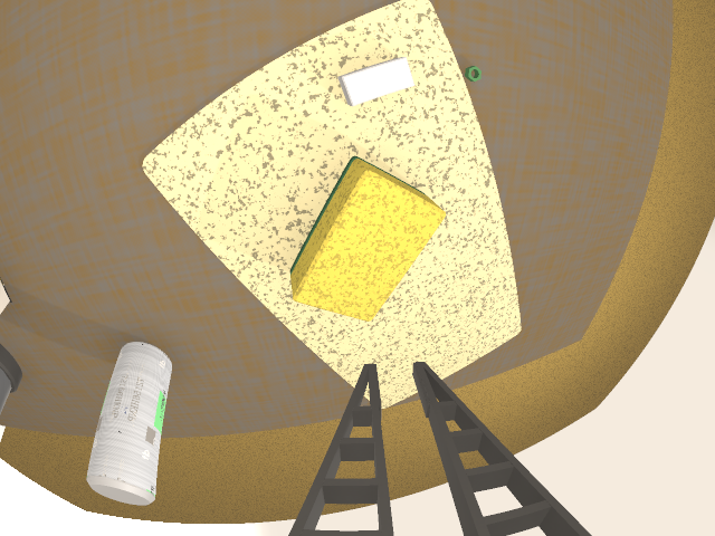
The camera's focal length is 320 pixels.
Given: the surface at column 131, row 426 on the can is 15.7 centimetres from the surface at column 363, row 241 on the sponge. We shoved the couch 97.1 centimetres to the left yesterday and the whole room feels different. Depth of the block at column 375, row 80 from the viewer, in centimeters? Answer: 11.3
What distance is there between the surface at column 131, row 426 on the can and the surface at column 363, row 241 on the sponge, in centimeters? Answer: 15.7
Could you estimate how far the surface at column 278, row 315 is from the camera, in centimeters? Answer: 18.4
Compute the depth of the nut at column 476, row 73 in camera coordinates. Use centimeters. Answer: 12.7
